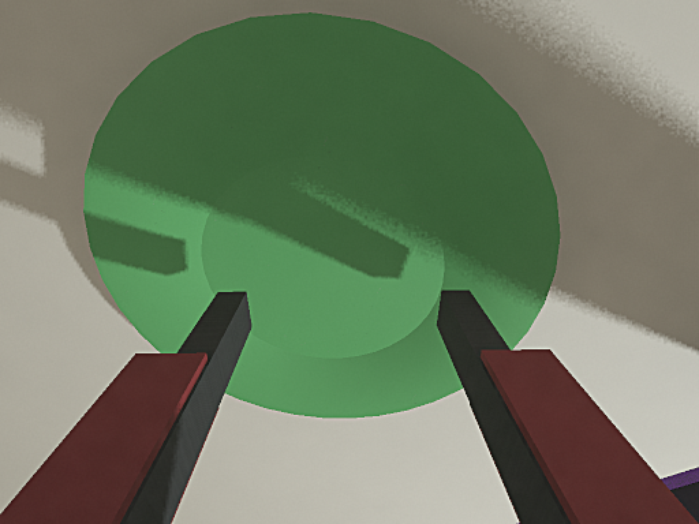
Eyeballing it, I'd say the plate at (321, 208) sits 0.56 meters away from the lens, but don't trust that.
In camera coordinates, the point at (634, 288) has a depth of 0.17 meters.
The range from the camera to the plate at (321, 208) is 0.15 meters.
